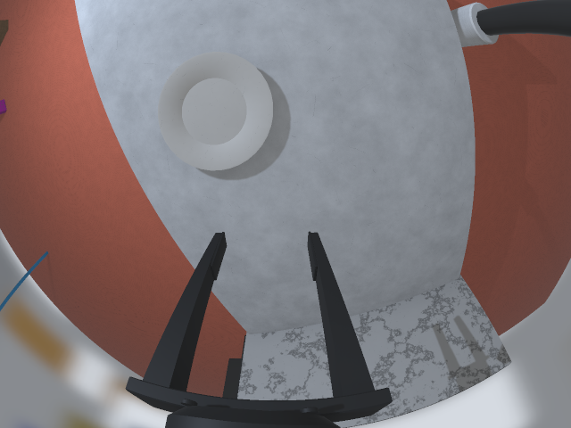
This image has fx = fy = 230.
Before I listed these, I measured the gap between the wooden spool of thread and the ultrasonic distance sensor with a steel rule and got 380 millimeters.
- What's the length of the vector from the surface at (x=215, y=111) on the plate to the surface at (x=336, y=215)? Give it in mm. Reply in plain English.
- The straight-line distance between the surface at (x=215, y=111) on the plate and the surface at (x=336, y=215) is 289 millimeters.
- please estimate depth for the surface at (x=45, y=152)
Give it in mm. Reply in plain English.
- The range from the camera to the surface at (x=45, y=152) is 963 millimeters.
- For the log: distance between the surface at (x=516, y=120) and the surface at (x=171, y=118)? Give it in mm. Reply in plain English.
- The distance from the surface at (x=516, y=120) to the surface at (x=171, y=118) is 1829 millimeters.
